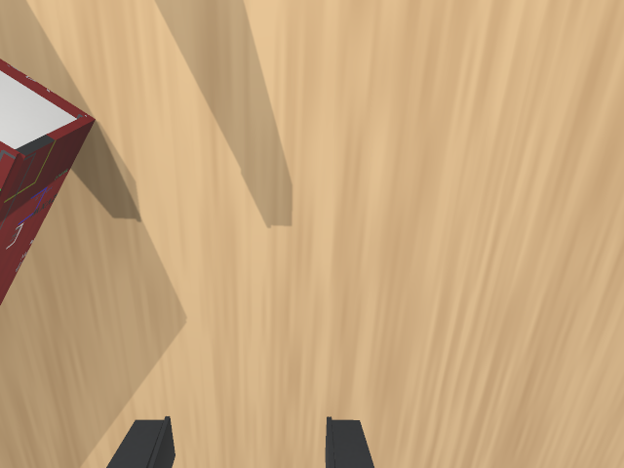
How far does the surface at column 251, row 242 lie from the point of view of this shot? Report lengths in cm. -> 12.5 cm.
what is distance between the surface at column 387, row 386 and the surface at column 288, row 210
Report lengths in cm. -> 6.5 cm
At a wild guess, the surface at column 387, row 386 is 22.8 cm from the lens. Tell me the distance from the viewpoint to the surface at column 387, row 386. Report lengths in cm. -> Maybe 14.6 cm.
